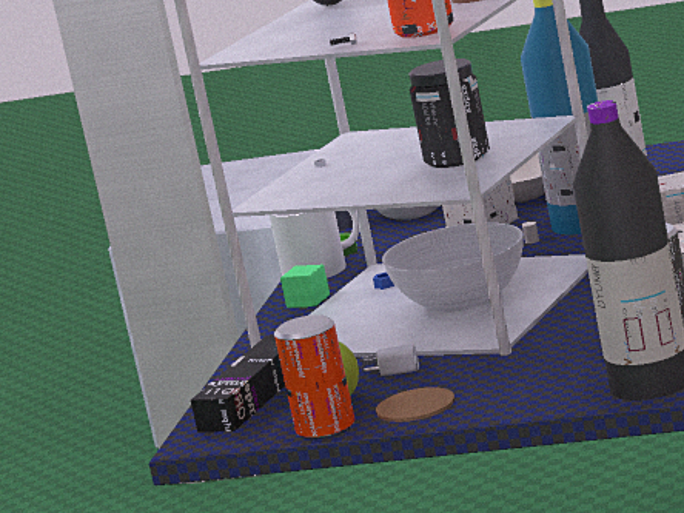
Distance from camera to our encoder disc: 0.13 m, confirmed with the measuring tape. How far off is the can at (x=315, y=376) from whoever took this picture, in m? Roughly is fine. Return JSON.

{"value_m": 2.7}

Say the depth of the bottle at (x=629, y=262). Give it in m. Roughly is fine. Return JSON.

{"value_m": 2.6}

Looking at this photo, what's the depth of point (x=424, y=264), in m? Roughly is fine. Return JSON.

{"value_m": 3.1}

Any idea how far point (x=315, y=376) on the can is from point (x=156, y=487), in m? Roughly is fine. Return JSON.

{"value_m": 1.8}

